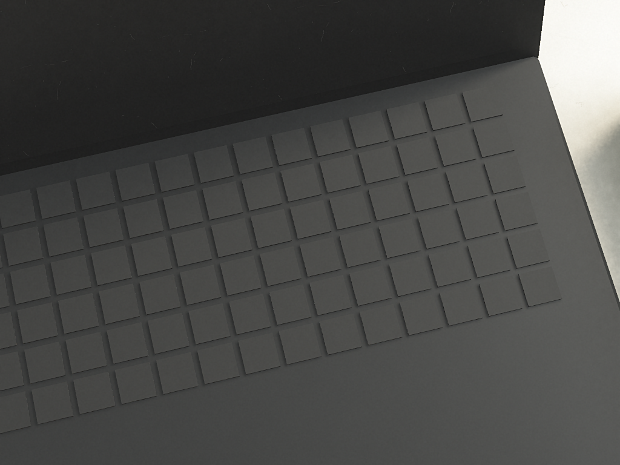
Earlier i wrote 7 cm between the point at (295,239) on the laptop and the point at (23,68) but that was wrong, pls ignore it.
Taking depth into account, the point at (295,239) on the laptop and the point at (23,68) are 15 cm apart.
